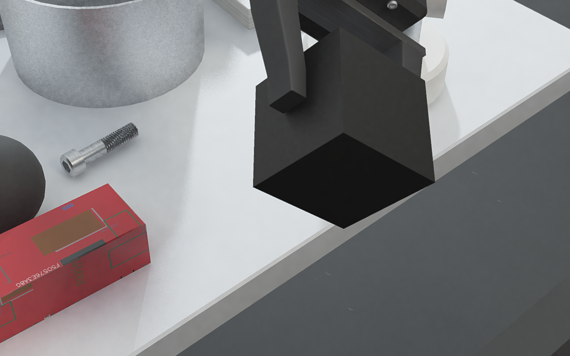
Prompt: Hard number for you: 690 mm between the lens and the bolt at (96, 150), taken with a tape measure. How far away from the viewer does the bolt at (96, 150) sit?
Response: 690 mm

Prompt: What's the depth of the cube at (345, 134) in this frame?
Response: Approx. 379 mm

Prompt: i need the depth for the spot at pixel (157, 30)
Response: Approx. 718 mm

